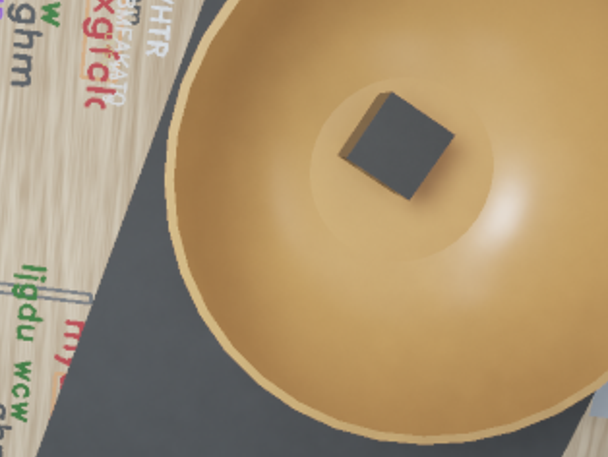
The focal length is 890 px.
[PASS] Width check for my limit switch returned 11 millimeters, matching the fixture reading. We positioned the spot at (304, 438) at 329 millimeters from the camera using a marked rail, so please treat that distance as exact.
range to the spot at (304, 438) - 329 millimeters
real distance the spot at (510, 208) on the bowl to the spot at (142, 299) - 132 millimeters
